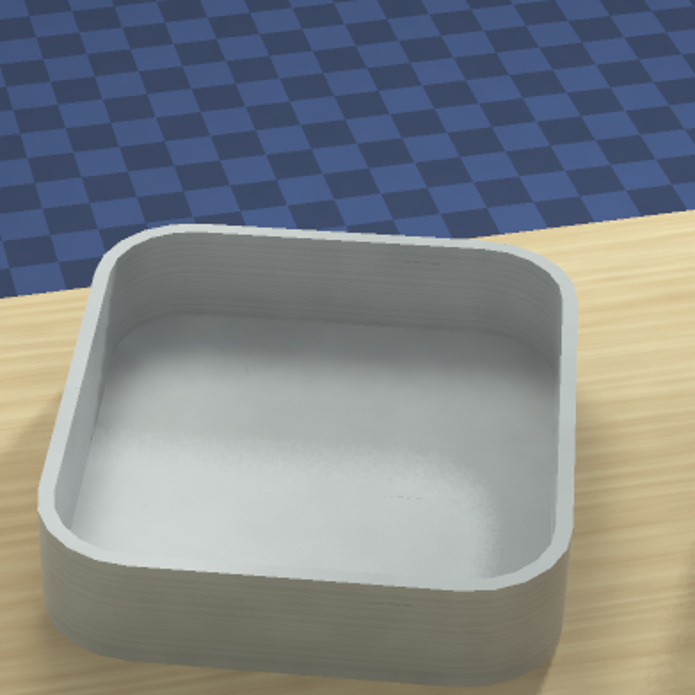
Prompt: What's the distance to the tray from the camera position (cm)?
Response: 95.2 cm

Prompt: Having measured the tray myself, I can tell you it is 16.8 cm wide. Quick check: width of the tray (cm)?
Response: 16.8 cm

